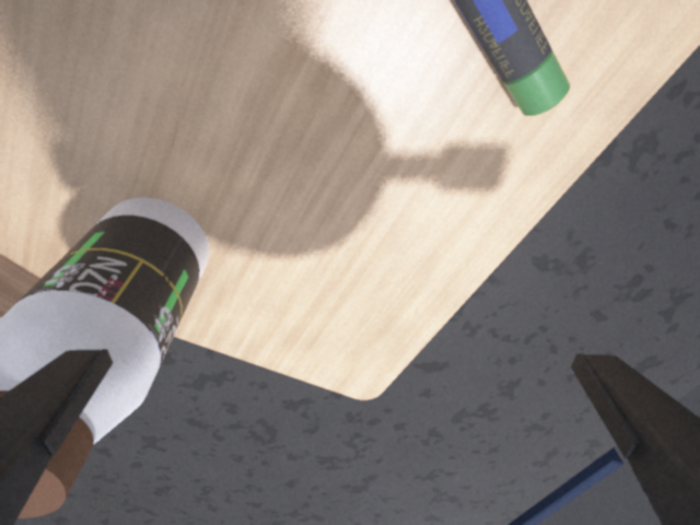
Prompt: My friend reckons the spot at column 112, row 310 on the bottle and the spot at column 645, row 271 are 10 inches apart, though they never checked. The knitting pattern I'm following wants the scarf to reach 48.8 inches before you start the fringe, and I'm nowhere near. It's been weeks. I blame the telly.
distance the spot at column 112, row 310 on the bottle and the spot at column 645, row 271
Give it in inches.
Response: About 8.5 inches.

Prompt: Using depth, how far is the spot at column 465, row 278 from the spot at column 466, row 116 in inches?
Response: About 2.9 inches.

